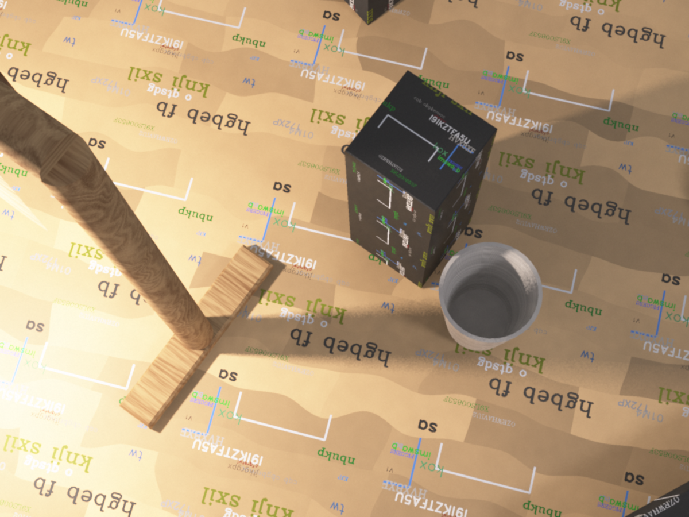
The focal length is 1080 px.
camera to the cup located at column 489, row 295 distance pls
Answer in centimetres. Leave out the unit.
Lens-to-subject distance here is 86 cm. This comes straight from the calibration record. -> 86
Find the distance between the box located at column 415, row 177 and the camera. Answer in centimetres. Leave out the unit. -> 68
